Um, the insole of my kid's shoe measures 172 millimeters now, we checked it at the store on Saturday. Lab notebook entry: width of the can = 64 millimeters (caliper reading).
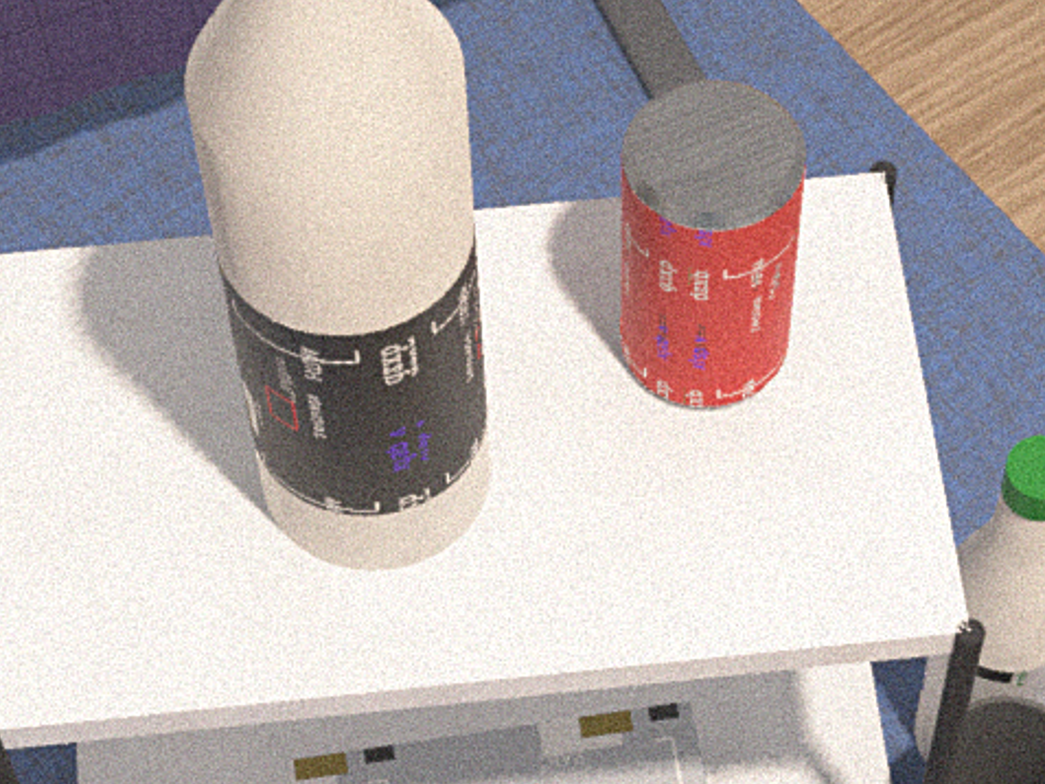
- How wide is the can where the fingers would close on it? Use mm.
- 64 millimeters
